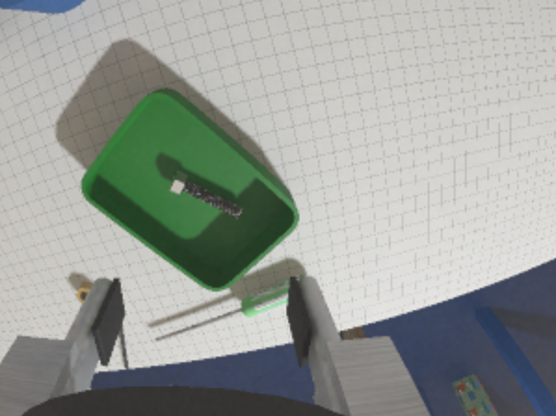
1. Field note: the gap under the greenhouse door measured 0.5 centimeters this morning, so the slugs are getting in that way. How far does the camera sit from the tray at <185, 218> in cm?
Approximately 23.1 centimeters.
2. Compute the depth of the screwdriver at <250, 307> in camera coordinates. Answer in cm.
Approximately 25.4 centimeters.
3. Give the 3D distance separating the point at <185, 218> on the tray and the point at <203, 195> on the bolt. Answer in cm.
Approximately 2.5 centimeters.
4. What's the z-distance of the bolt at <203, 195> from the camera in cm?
Approximately 21.7 centimeters.
